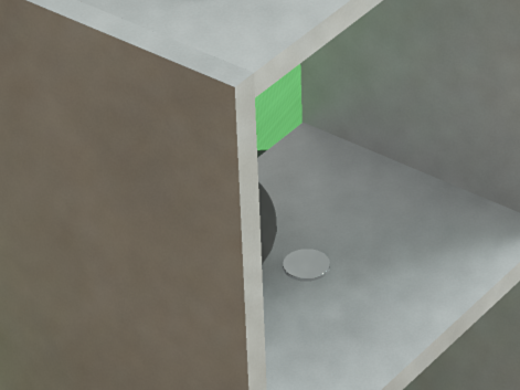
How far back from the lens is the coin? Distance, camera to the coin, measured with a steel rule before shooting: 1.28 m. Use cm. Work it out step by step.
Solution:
Distance from the camera = 128.0 cm (as stated)
Answer: 128.0 cm
